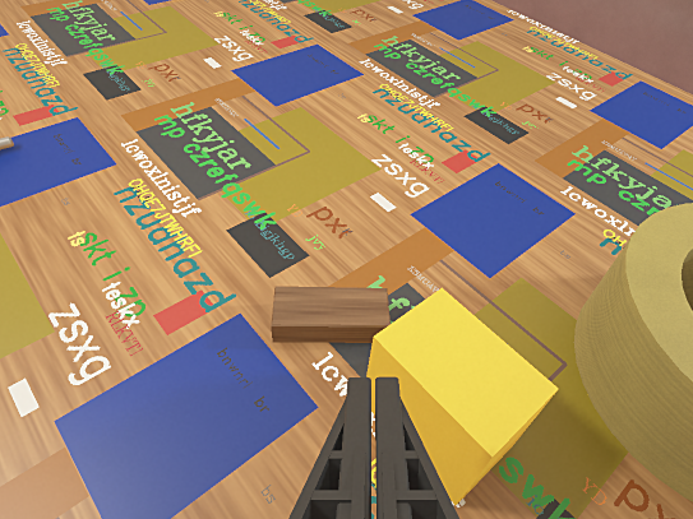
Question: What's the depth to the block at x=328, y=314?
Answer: 201mm

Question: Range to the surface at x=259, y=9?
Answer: 413mm

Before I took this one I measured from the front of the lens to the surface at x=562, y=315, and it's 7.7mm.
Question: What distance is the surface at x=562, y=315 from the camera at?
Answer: About 222mm, going by the photo. Is 7.7mm a typo?

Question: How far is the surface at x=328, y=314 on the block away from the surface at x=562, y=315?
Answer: 107mm

